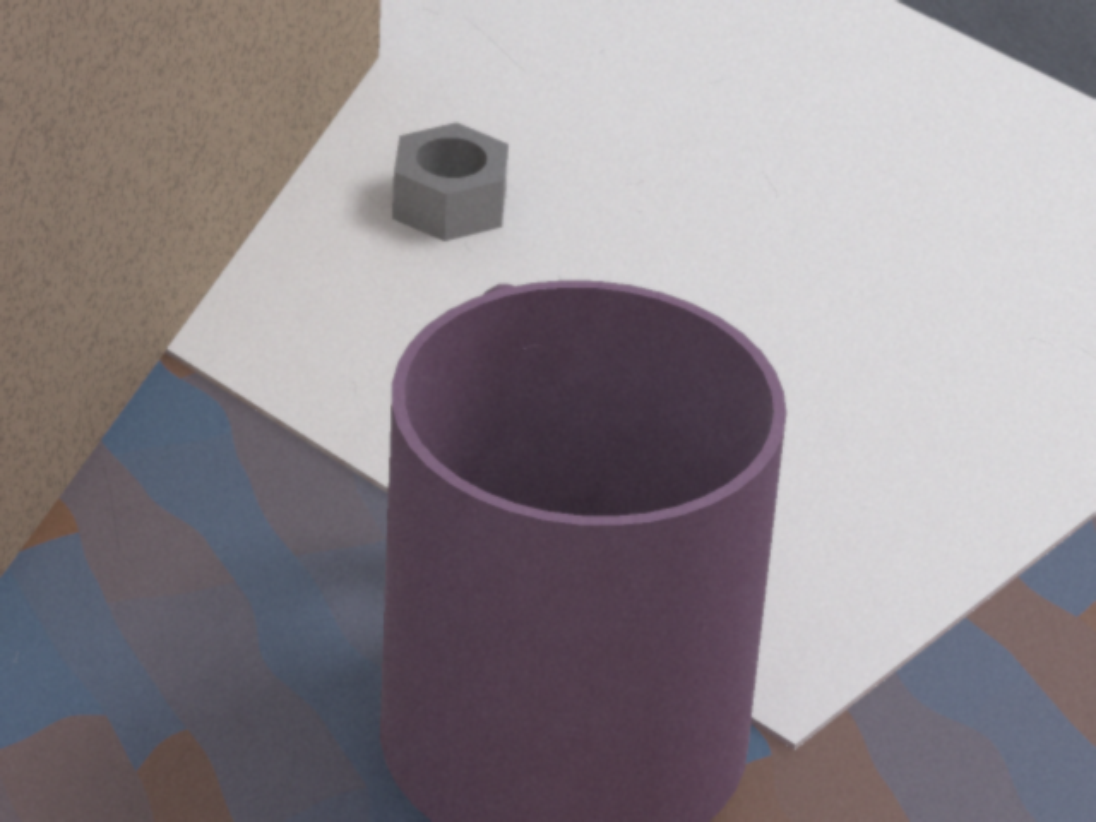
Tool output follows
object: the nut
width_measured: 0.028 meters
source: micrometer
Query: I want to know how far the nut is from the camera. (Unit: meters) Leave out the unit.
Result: 0.952
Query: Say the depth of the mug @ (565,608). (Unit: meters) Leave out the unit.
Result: 0.743
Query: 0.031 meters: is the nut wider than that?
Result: Nope.
